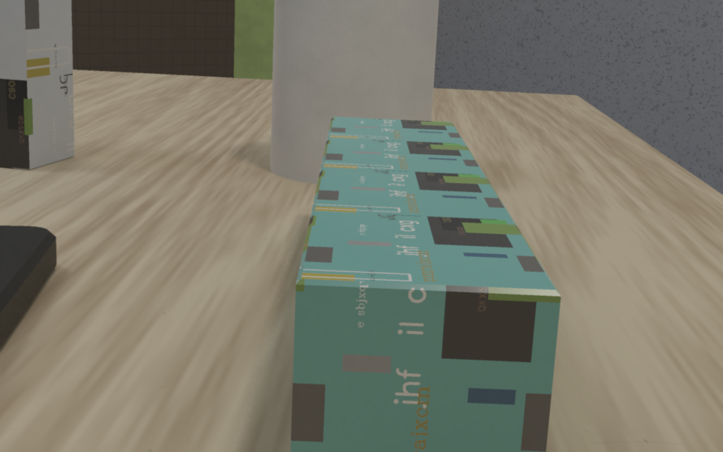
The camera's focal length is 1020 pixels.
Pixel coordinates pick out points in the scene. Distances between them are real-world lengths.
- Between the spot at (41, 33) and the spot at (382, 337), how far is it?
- 33 centimetres
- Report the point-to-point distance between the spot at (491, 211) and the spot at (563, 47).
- 400.5 centimetres
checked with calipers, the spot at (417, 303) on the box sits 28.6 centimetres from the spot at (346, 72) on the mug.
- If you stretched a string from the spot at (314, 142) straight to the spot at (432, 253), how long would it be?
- 27.1 centimetres
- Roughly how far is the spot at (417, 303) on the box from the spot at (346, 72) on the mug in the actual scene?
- 28.6 centimetres
